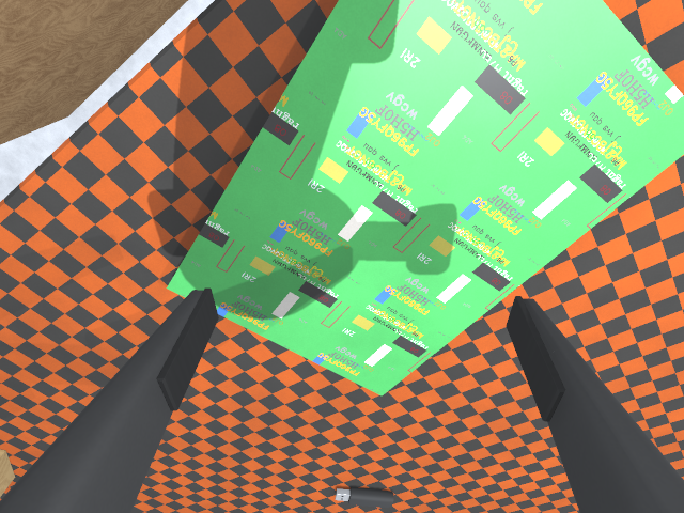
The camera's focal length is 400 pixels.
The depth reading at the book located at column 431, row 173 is 17 centimetres.
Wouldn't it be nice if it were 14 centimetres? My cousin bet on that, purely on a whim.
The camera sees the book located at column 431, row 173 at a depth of 17 centimetres.
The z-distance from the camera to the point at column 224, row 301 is 22 centimetres.
